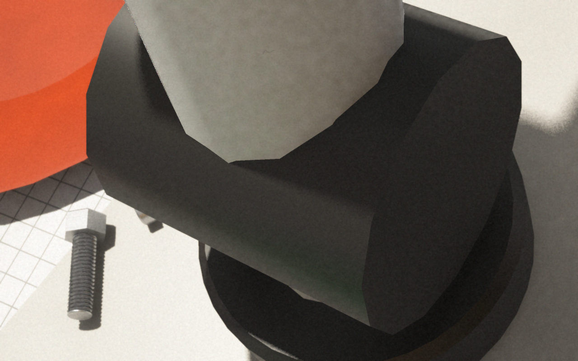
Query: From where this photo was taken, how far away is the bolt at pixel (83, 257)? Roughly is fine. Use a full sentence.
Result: The bolt at pixel (83, 257) has a depth from the camera of 0.43 m.
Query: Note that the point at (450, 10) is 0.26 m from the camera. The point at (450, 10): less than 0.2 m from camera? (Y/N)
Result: N
